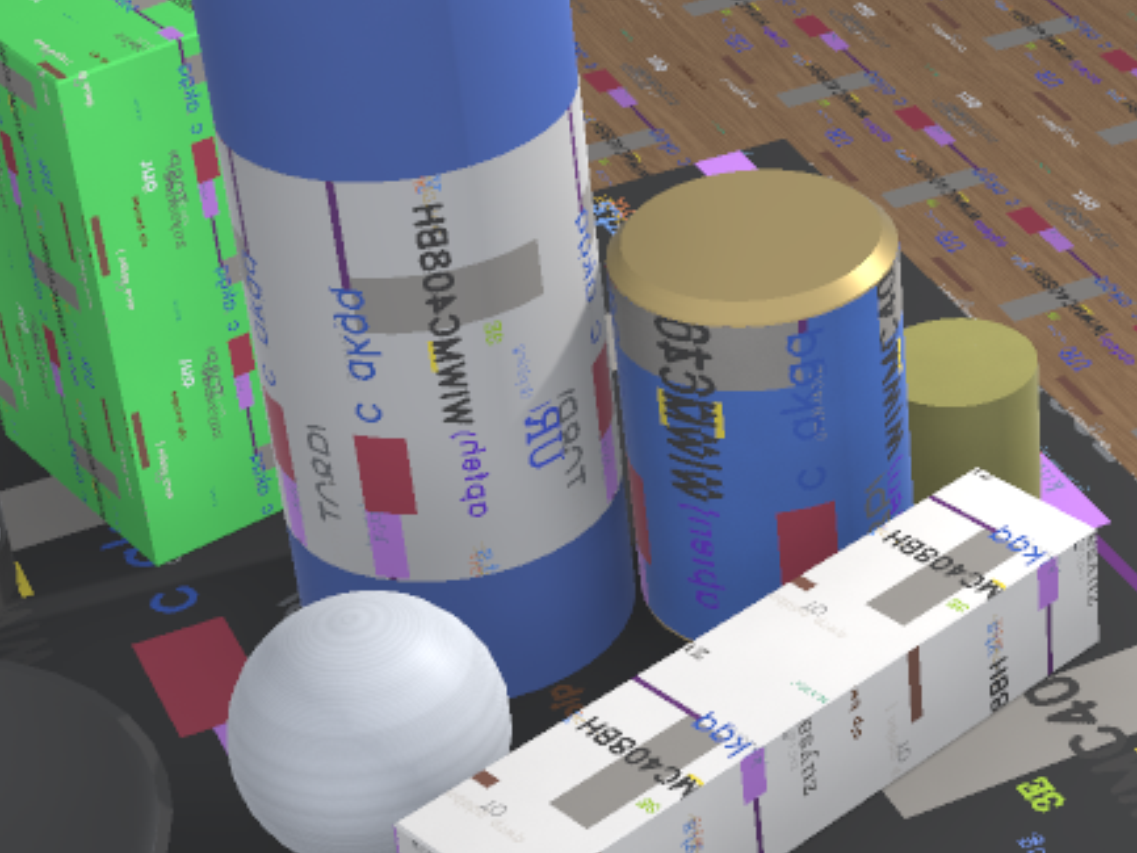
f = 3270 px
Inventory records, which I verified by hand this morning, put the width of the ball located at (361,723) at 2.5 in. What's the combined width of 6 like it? 15 in
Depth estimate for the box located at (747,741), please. 30 in
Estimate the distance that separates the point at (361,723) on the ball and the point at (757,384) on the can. 5 in
